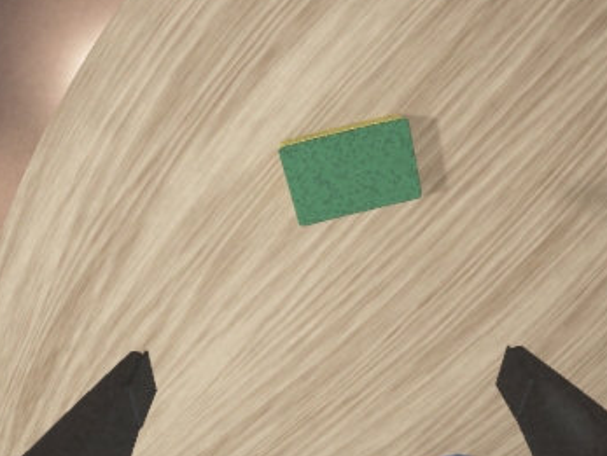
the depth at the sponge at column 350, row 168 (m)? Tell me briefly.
About 0.324 meters from the camera.
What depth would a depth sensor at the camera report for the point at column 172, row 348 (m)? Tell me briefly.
Around 0.421 meters.
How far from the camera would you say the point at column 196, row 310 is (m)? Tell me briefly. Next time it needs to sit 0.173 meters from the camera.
Roughly 0.404 meters from the viewpoint.
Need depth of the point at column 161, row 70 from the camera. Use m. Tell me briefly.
Maybe 0.322 meters.
